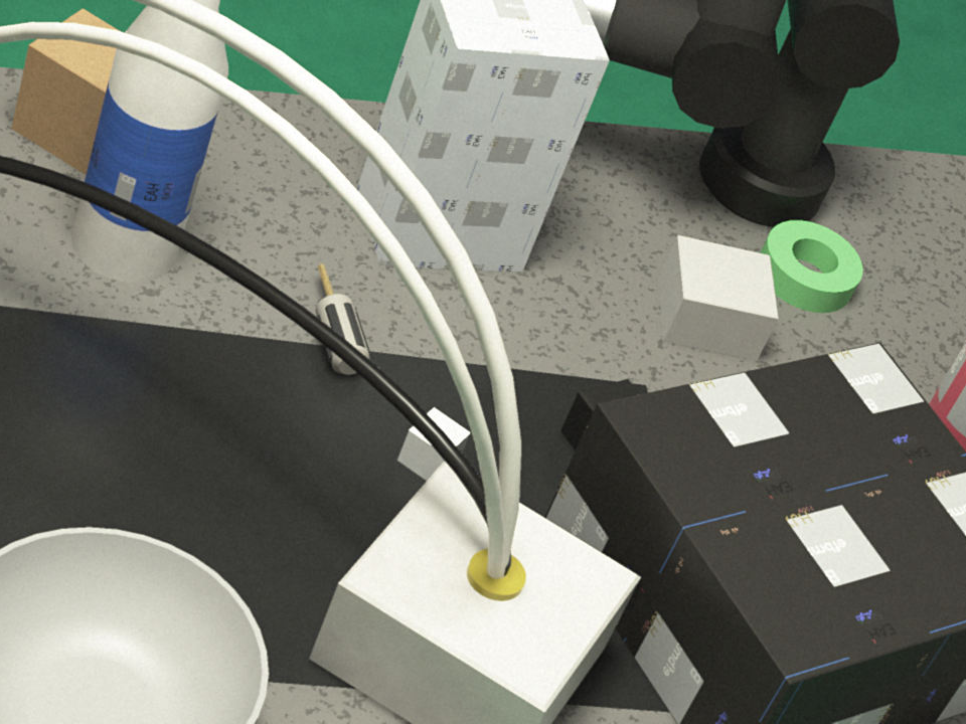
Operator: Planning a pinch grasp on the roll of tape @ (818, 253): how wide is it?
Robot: about 0.06 m
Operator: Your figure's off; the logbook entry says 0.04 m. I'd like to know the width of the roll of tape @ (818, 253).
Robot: 0.04 m
